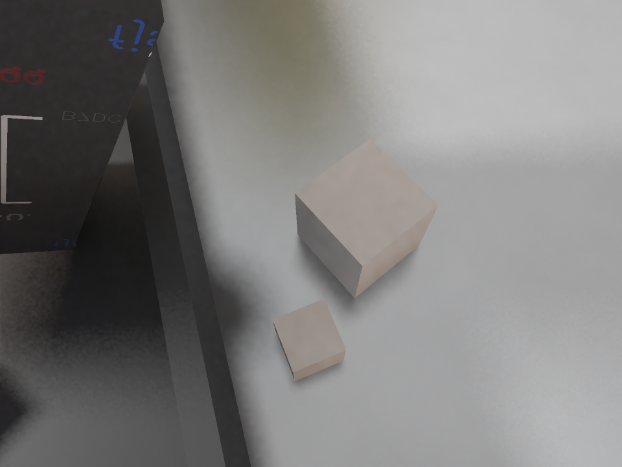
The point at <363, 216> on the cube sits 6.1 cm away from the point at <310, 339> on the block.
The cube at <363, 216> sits 23.7 cm from the camera.
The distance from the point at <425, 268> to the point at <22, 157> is 19.4 cm.
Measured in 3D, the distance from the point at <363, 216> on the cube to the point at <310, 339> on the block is 6.1 cm.
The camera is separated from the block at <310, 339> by 23.5 cm.
